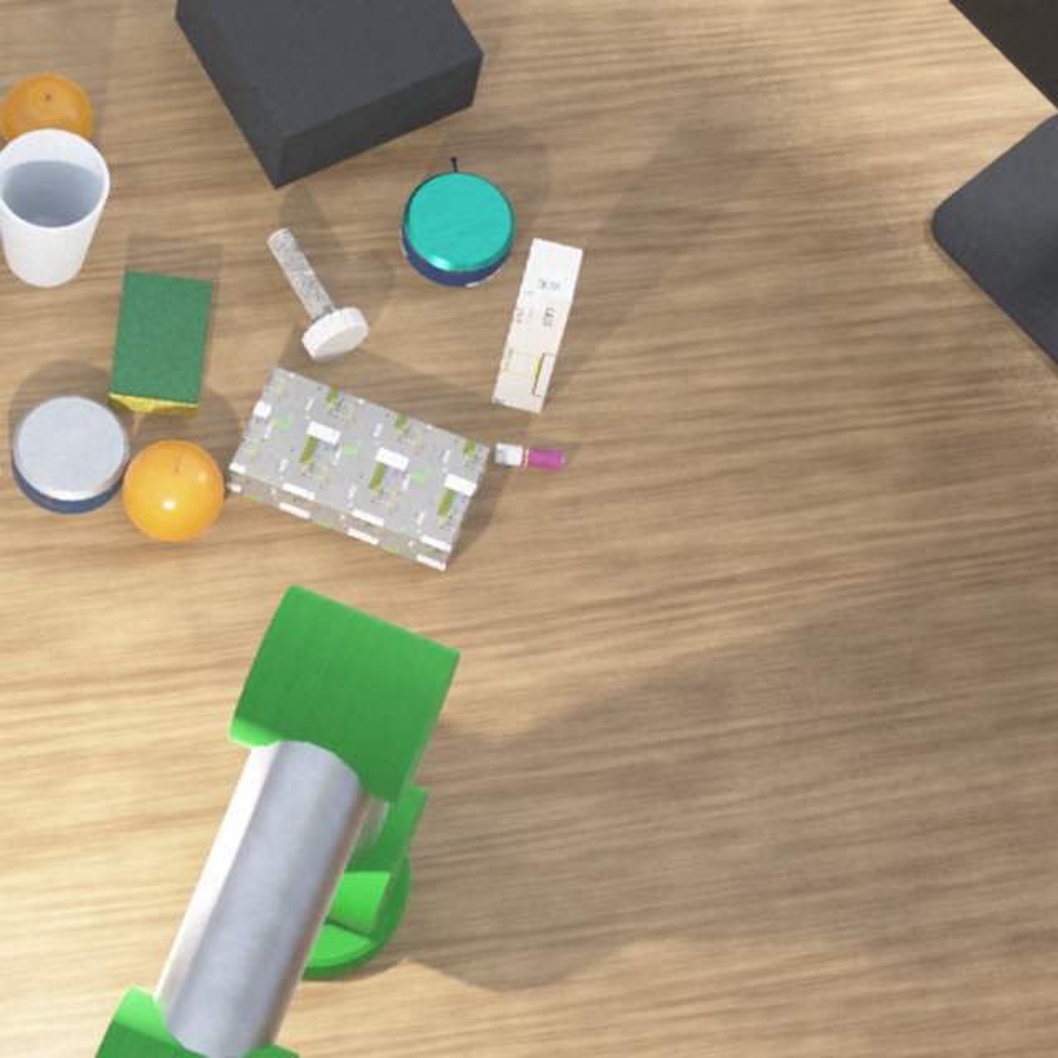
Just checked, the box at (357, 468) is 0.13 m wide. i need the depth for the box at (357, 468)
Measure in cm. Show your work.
True size = 13.0 cm, as given
Edges: (334, 529), (380, 407)
Apparent size = √((380 − 334)² + (529 − 407)²) = 130 px
Focal length ≈ 5340 px
Distance from the camera = focal length × true size ÷ apparent size = 5340 × 13.0 ÷ 130 = 534.0 cm
